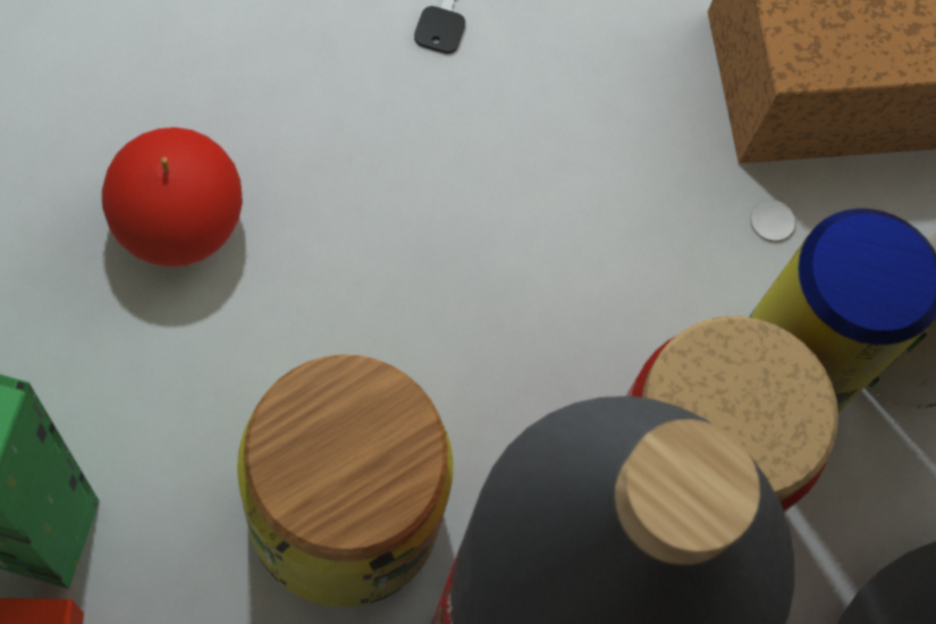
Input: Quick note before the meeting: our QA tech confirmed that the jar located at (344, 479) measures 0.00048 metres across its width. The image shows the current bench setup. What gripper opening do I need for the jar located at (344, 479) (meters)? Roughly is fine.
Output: I think there's been a mix-up: it looks like 0.08 metres, not 0.00048 metres.
